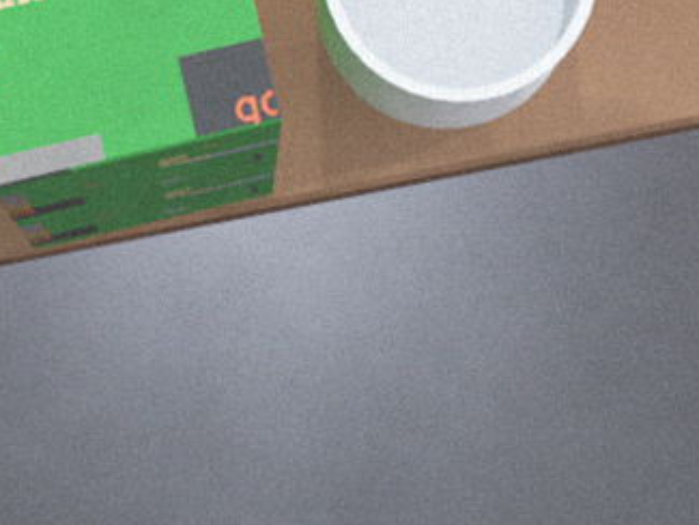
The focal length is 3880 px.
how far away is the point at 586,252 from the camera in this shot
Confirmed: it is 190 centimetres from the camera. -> 190 centimetres from the camera.
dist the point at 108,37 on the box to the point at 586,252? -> It comes to 101.3 centimetres.
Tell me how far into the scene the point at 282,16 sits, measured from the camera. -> The camera is 111.8 centimetres from the point at 282,16.
